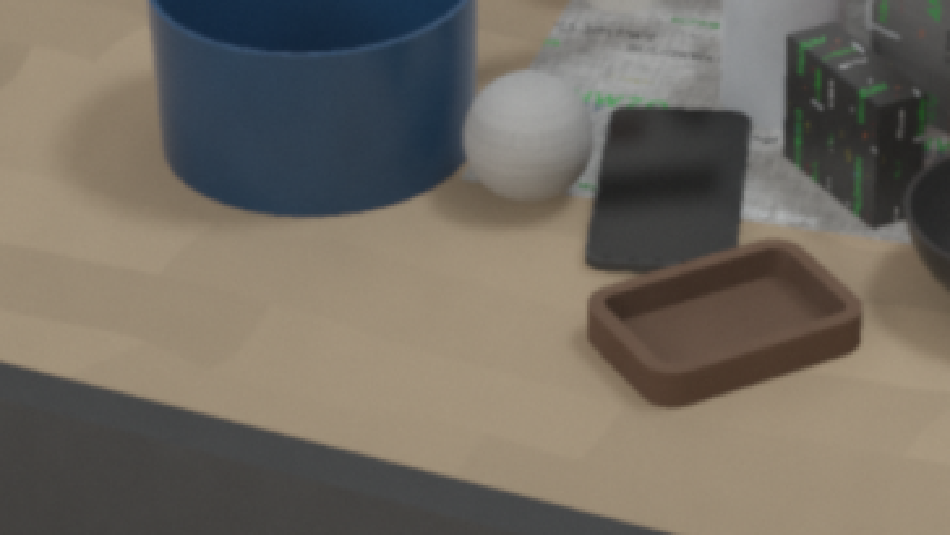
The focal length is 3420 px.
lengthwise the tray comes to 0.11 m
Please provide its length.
Along its longest axis, the tray measures 0.11 m.
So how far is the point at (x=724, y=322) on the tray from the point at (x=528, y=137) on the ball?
The point at (x=724, y=322) on the tray and the point at (x=528, y=137) on the ball are 0.13 m apart.
